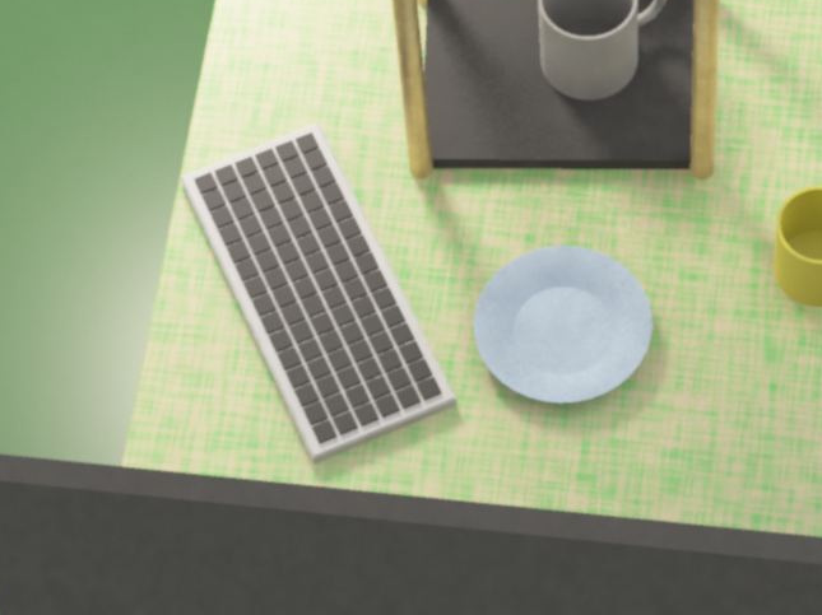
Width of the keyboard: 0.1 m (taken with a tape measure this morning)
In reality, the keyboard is 0.1 m wide.
